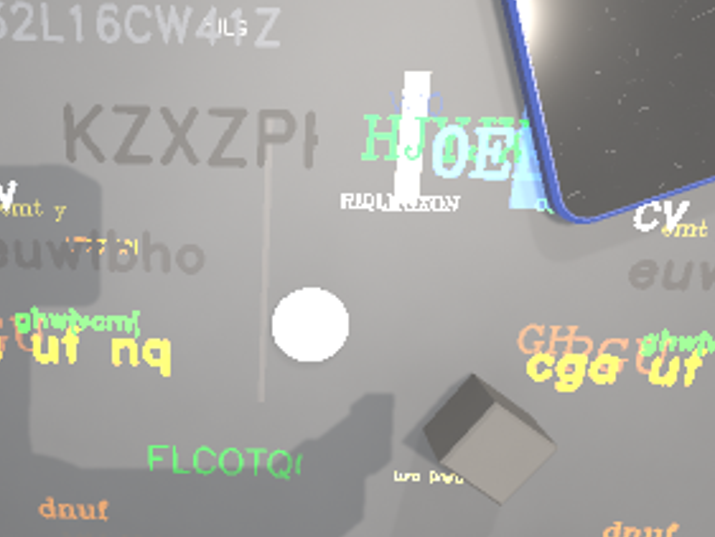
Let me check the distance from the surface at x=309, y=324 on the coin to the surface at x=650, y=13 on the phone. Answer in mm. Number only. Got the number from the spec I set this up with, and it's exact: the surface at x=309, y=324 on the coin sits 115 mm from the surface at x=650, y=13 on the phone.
115

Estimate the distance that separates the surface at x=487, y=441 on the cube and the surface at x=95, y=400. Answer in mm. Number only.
118

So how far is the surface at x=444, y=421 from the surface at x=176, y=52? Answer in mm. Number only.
128

